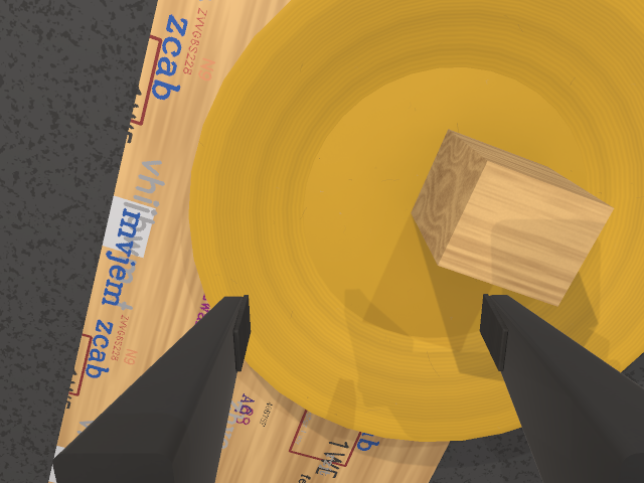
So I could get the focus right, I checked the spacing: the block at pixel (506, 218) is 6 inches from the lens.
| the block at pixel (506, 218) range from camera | 6 inches. |
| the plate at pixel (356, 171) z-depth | 8 inches. |
